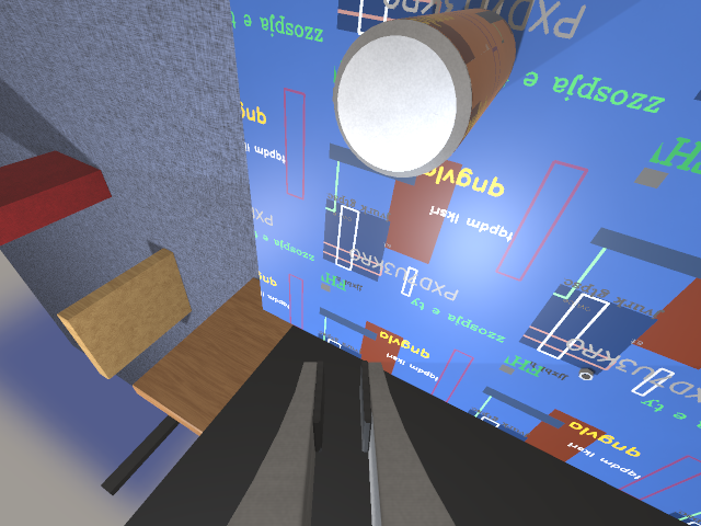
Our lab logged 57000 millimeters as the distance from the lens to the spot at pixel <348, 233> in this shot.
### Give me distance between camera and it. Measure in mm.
About 344 millimeters, going by the photo. Is 57000 millimeters a typo?

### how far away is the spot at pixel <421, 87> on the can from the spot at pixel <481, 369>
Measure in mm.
329 millimeters

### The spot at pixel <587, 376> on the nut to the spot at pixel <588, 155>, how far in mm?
204 millimeters

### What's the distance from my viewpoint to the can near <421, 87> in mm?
112 millimeters

